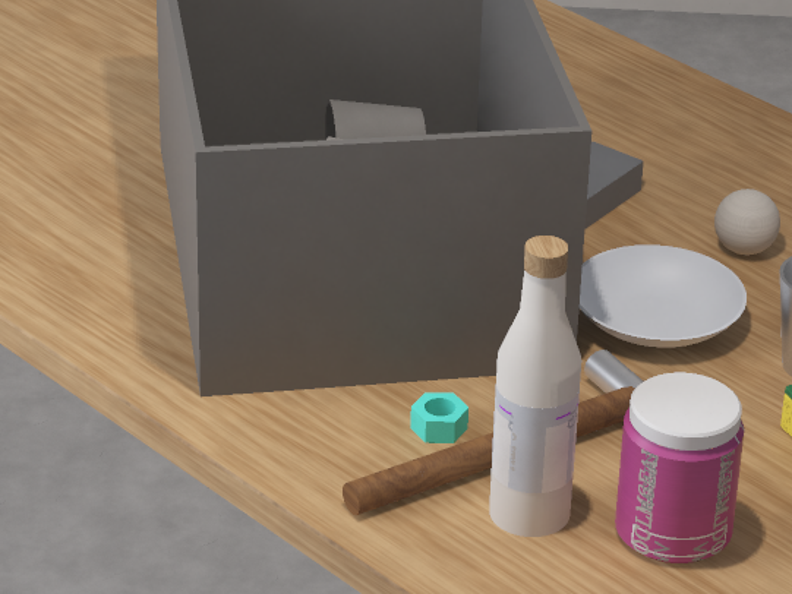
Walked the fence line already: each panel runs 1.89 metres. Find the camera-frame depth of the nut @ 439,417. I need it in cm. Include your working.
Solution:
Real size ≈ 4.3 cm
Edge pixels: (412, 417), (467, 417)
Size in the image = 467 - 412 = 55 px
Focal length ≈ 2570 px
Distance from the camera = focal length * real size / size in the image = 2570 * 4.3 / 55 = 200.9 cm
